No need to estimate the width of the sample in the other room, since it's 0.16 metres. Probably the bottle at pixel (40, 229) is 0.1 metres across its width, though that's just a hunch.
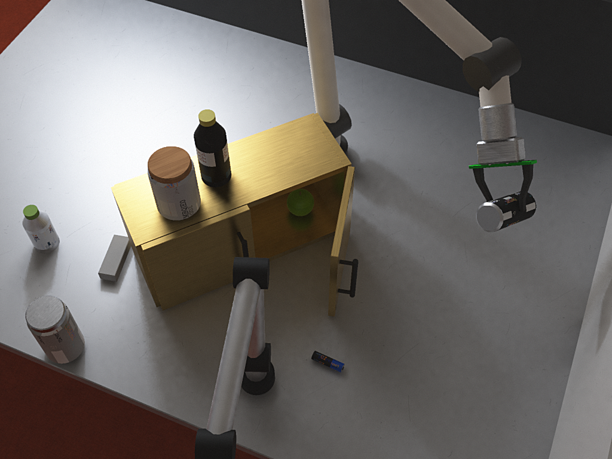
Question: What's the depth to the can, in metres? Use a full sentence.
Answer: The can sits 1.32 metres from the camera.

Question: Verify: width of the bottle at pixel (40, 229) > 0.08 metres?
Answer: no

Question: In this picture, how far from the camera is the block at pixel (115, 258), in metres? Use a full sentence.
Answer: The camera is separated from the block at pixel (115, 258) by 1.63 metres.

